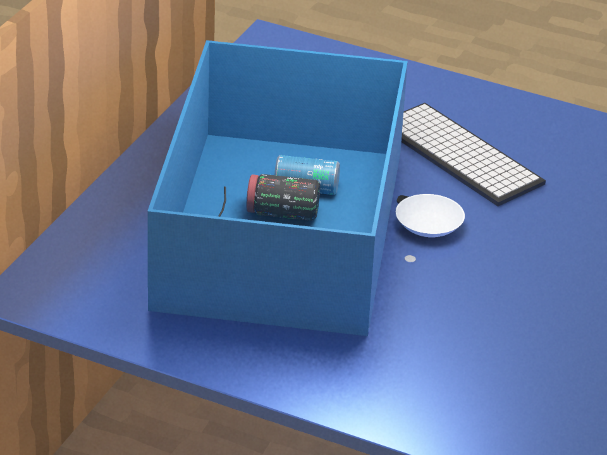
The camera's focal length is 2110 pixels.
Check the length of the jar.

14 cm

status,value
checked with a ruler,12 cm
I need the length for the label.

12 cm

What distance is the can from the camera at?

360 cm

